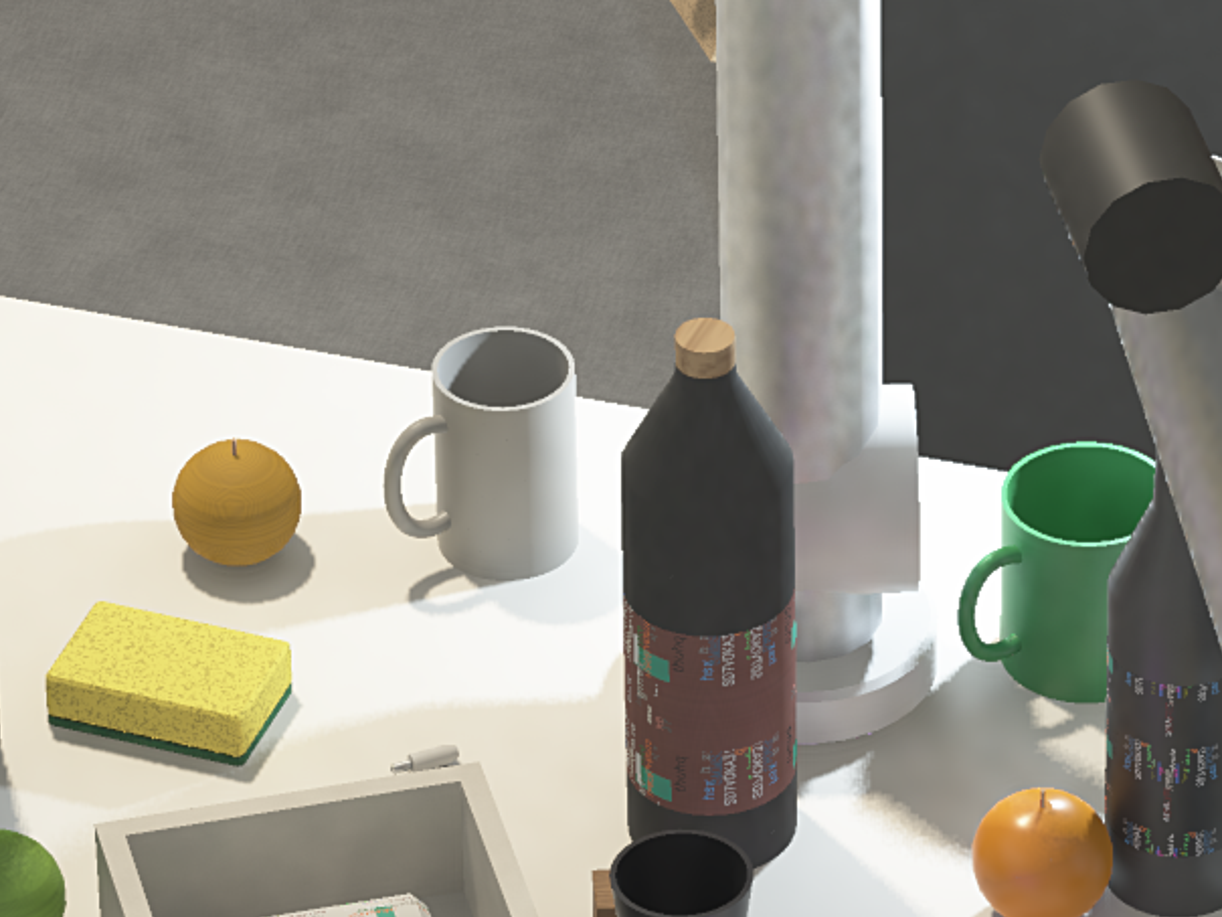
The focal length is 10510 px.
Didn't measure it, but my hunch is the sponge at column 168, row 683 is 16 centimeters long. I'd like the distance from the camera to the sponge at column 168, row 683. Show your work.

True size ~ 12.0 cm
Endpoints: (57, 658), (281, 708)
Apparent size = sqrt((281 - 57)**2 + (708 - 658)**2) = 230 px
Depth = focal length * true size / apparent size = 10510 * 12.0 / 230 = 548.3 cm
